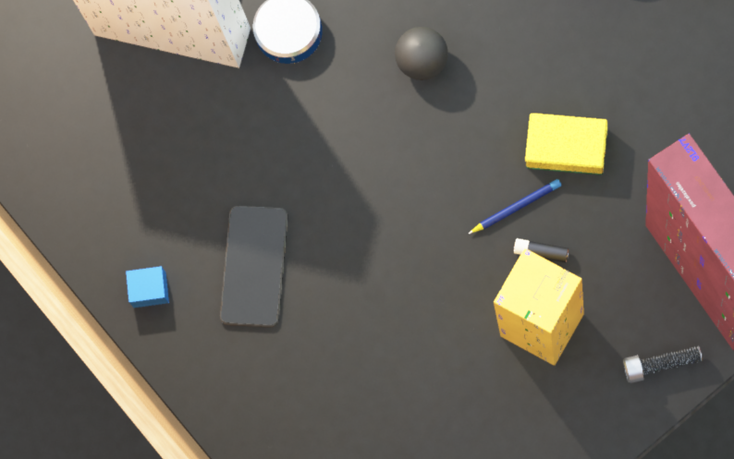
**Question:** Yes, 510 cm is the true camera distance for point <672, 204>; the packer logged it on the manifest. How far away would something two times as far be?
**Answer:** 1020 cm

